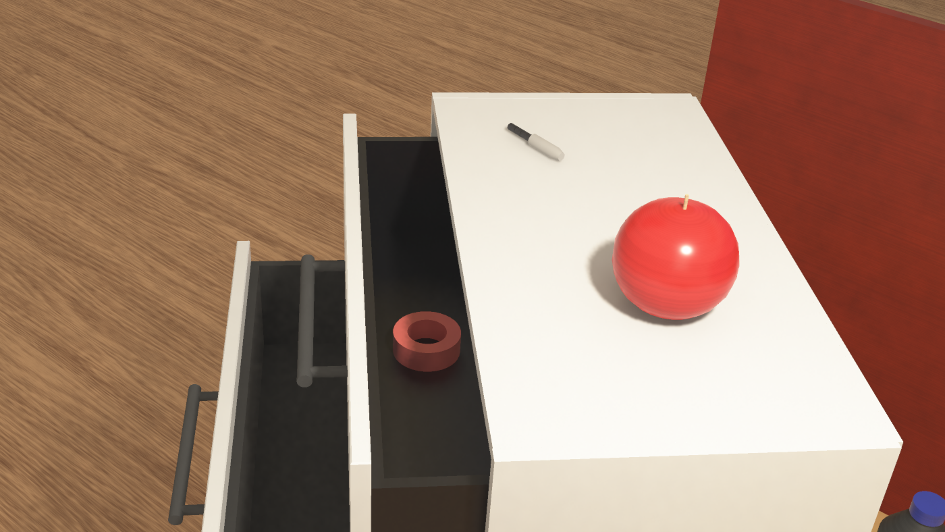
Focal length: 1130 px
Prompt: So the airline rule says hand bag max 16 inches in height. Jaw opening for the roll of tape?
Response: 2.1 inches

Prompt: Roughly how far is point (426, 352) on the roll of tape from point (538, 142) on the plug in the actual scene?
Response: 7.8 inches

